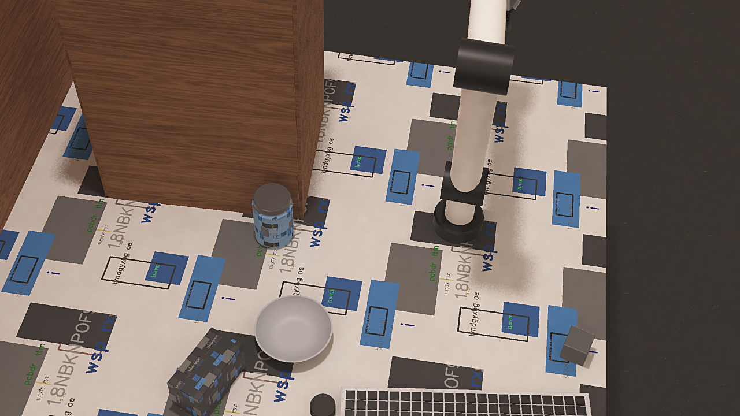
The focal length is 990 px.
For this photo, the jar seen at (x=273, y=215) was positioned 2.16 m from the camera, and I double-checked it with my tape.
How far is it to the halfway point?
1.08 m
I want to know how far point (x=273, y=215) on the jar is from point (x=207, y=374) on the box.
0.39 m
